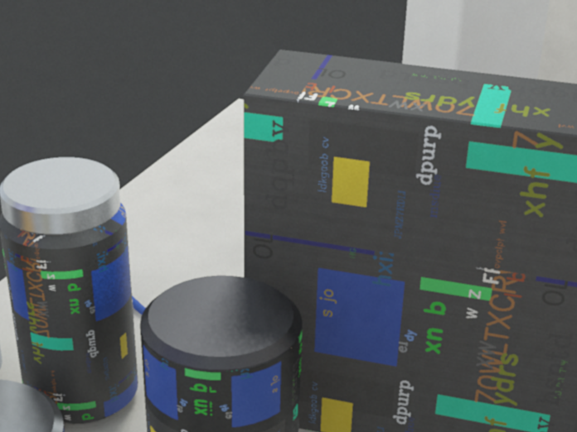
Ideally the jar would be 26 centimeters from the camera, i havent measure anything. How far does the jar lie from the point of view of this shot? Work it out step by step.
Physical size ~ 6.3 cm
Opposite edges: (9, 294), (131, 286)
Size in pixels = sqrt((131 - 9)**2 + (294 - 286)**2) = 122 px
Focal length ~ 1100 px
Distance = focal length * physical size / size in pixels = 1100 * 6.3 / 122 = 56.8 cm
